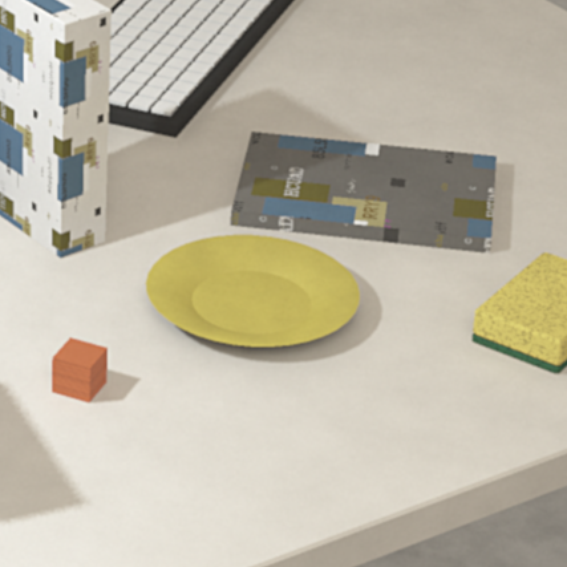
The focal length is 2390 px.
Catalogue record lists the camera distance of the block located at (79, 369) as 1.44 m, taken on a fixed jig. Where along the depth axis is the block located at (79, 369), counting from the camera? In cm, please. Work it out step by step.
Distance ≈ 144.0 cm (as stated)
Answer: 144.0 cm
